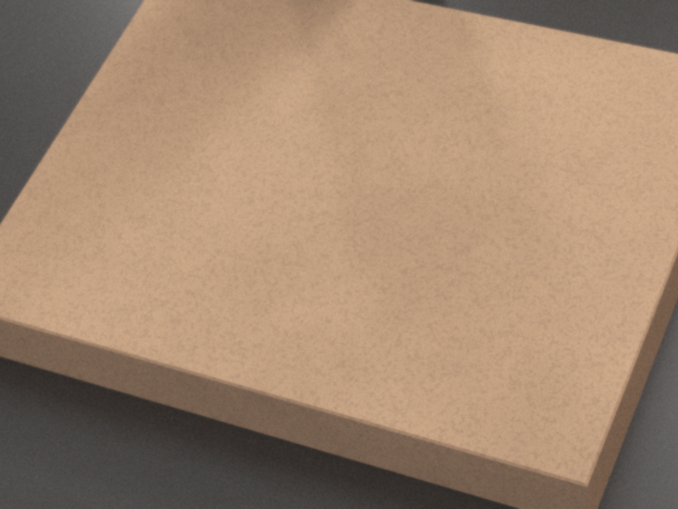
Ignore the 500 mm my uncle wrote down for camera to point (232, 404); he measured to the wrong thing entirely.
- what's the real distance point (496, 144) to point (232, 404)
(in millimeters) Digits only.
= 136
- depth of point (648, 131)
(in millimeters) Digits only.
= 682
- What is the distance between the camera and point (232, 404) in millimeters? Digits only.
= 649
